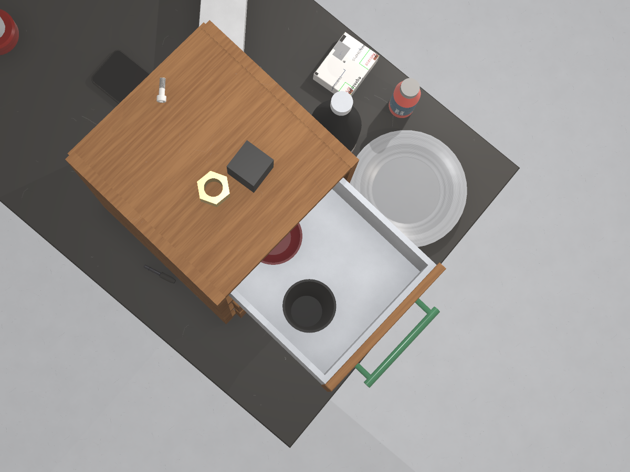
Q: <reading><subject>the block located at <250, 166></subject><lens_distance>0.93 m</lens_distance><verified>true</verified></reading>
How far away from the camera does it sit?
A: It's 0.93 m away.
